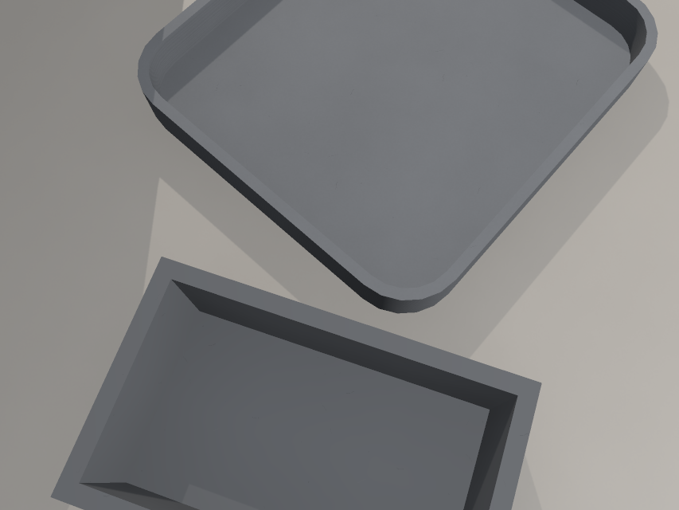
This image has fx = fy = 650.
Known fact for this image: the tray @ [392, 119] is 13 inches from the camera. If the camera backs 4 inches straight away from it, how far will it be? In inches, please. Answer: 17
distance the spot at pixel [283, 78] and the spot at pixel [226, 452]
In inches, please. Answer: 7
